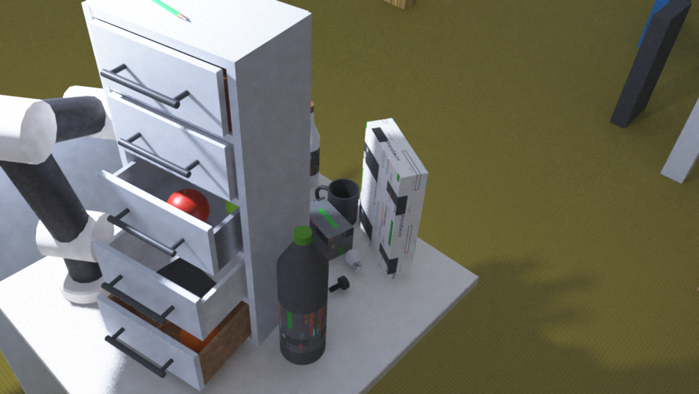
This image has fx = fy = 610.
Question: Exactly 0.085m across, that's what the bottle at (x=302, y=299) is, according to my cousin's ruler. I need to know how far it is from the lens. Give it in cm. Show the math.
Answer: Real span = 8.5 cm, as given
Edge pixels: (277, 295), (327, 295)
Apparent span = 327 − 277 = 50 px
Distance from the camera = focal length × real span / apparent span = 610 × 8.5 / 50 = 103.7 cm
